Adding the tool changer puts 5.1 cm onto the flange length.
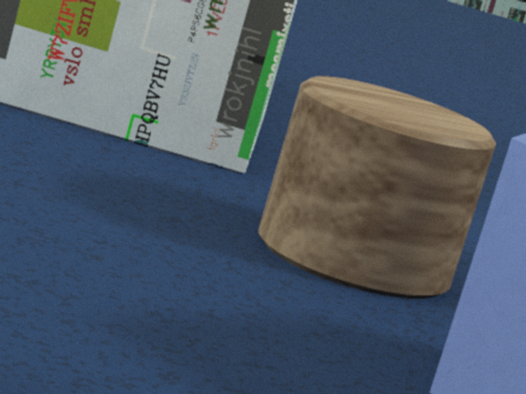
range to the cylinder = 36.1 cm.
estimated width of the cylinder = 4.1 cm.
